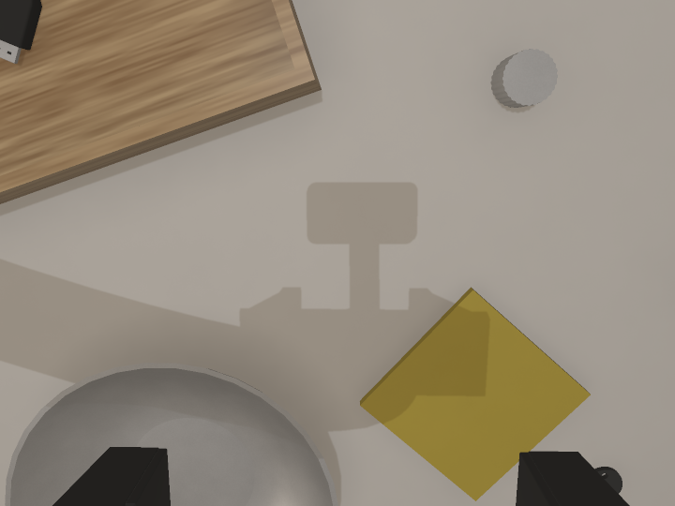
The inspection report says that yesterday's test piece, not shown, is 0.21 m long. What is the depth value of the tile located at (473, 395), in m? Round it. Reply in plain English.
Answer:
Along the camera's viewing axis, the tile located at (473, 395) is 0.34 m out.
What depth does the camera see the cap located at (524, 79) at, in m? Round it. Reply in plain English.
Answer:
Relative to the camera, the cap located at (524, 79) sits at a depth of 0.28 m.
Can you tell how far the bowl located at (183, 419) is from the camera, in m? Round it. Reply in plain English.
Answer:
The camera is separated from the bowl located at (183, 419) by 0.35 m.
